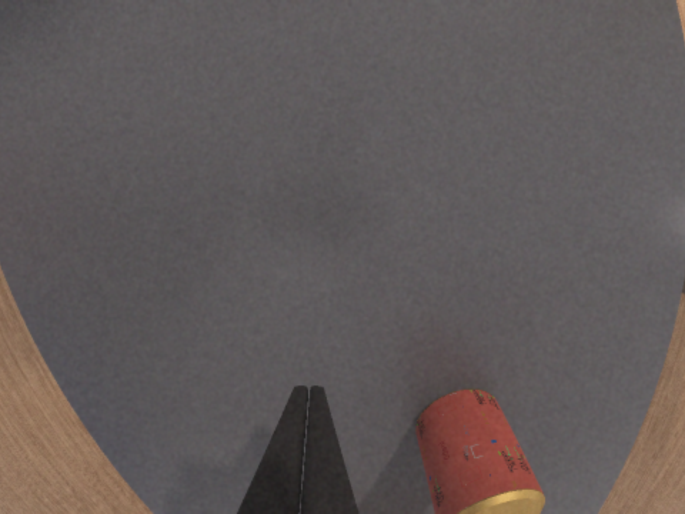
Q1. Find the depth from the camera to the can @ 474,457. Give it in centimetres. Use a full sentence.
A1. Relative to the camera, the can @ 474,457 sits at a depth of 20.8 cm.

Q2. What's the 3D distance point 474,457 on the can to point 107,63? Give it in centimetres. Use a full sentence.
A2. The Euclidean distance from point 474,457 on the can to point 107,63 measures 34.9 cm.

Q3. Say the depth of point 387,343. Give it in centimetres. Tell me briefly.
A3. The z-distance from the camera to point 387,343 is 25.8 cm.

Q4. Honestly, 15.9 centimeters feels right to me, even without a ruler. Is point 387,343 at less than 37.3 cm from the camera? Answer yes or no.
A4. yes

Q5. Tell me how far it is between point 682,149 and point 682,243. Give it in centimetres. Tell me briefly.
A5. As the crow flies, point 682,149 to point 682,243 is 8.6 cm.

